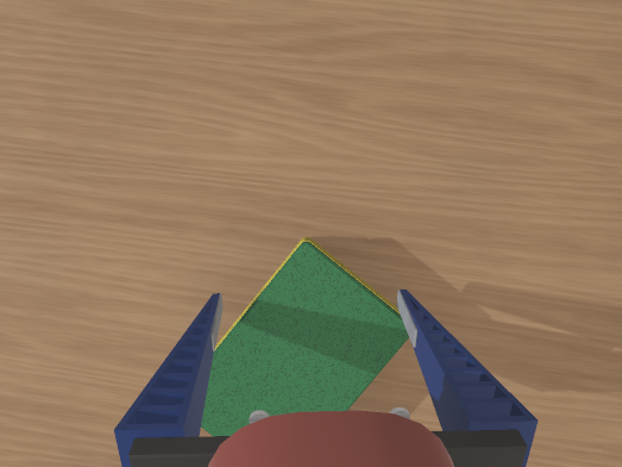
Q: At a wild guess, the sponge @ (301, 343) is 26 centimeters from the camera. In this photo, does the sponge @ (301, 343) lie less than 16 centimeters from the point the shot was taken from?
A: no
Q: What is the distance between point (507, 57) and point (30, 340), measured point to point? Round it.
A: ~26 centimeters
